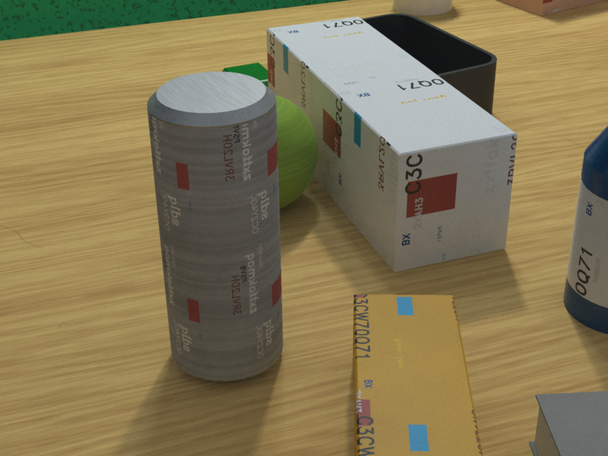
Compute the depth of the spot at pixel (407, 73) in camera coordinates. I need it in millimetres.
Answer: 591 mm from the camera.
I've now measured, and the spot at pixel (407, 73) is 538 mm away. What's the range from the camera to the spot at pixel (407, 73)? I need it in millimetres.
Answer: According to the information above, 538 mm.
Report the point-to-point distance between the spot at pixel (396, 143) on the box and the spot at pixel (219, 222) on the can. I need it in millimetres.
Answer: I get 125 mm.
